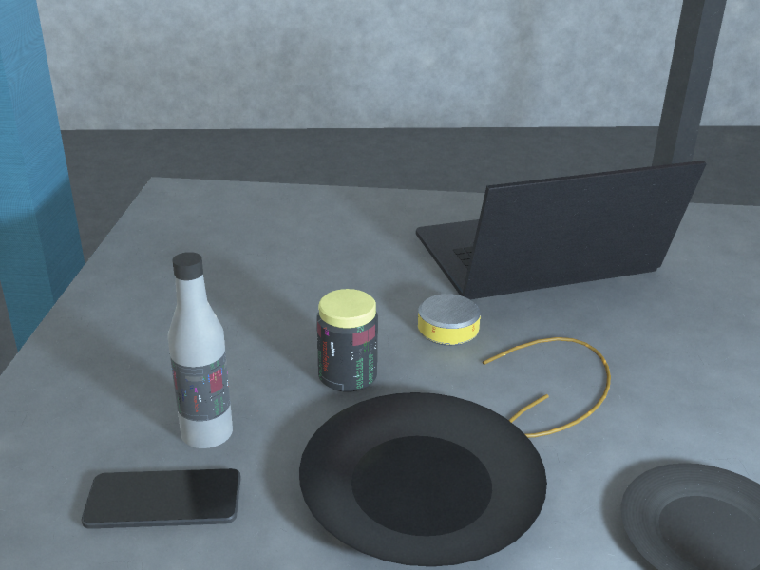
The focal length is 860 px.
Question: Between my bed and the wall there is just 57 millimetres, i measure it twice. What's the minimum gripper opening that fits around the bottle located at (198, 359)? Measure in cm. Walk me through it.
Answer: Distance from the camera: about 93.1 cm
Edges: (170, 353), (224, 346)
Apparent size = sqrt((224 - 170)^2 + (353 - 346)^2) = 54 px
Physical size = distance from the camera * apparent size / focal length = 93.1 * 54 / 860 = 5.8 cm
